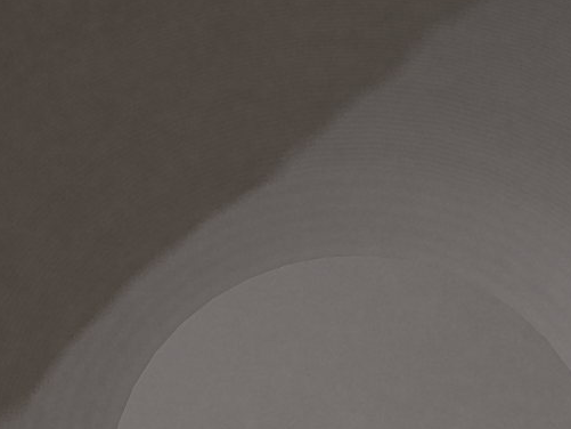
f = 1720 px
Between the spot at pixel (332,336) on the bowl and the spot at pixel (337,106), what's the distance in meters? about 0.038 m
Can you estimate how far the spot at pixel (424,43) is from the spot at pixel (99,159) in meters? about 0.055 m
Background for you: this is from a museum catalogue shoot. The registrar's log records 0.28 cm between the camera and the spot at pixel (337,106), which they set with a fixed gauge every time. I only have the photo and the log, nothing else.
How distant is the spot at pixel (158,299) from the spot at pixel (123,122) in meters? about 0.029 m
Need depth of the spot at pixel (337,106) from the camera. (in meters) That 0.28 cm doesn't fit this picture. I'd estimate 0.282 m.
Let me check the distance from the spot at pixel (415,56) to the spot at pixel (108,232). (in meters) about 0.057 m
